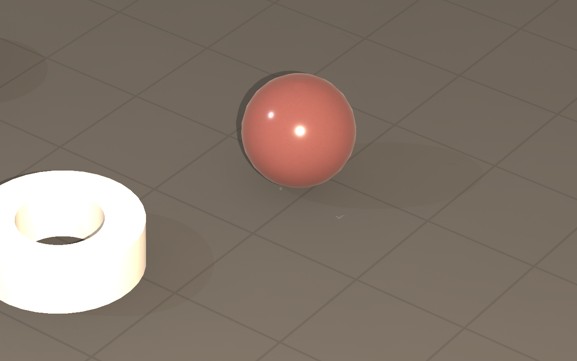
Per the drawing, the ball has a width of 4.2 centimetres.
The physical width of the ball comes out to 4.2 centimetres.
